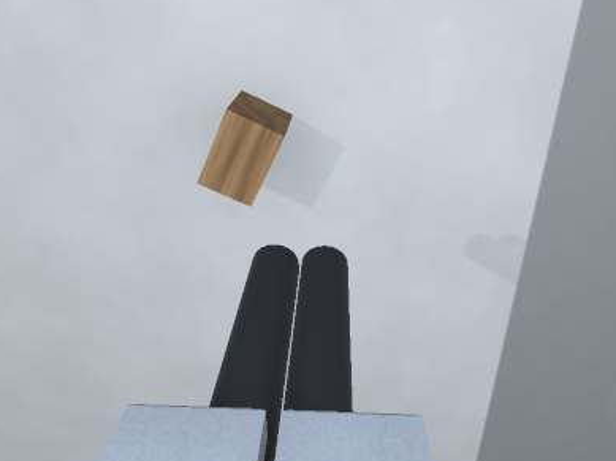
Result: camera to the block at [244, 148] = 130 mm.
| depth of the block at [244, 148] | 130 mm. |
